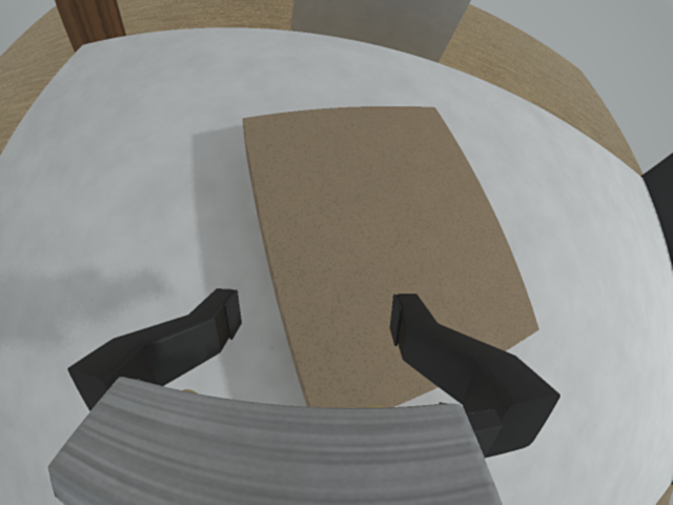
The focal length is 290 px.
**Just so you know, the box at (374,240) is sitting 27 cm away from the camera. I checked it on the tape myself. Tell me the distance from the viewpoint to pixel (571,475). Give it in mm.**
About 264 millimetres

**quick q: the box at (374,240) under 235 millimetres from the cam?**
No

